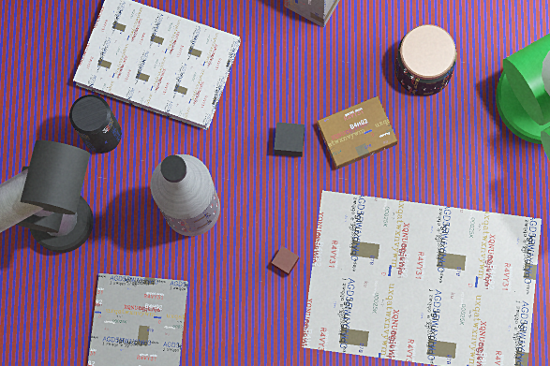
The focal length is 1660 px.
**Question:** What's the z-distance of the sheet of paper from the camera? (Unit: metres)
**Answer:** 2.21 m.

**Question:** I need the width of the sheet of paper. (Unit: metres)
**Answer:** 0.21 m.

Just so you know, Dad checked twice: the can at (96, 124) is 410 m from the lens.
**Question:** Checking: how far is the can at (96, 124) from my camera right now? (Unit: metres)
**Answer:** I think there's been a mix-up: it looks like 2.13 m, not 410 m.

